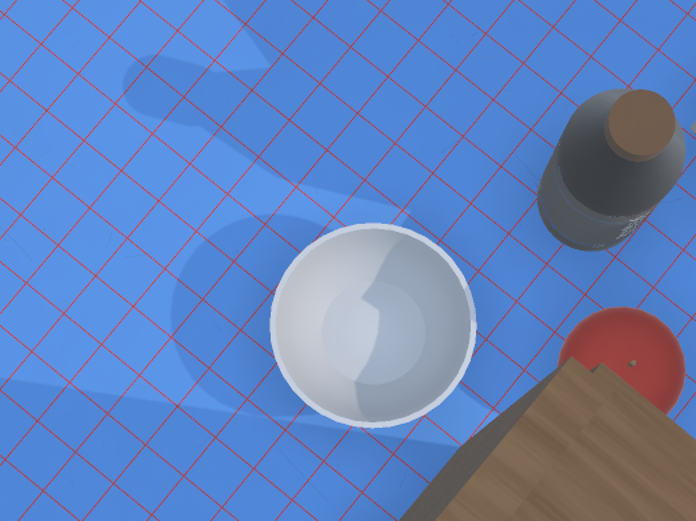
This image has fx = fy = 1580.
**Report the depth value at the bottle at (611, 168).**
727 millimeters

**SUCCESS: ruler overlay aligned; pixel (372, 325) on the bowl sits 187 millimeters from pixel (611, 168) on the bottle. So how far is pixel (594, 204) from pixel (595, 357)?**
89 millimeters

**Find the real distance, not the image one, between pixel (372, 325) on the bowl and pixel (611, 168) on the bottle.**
187 millimeters

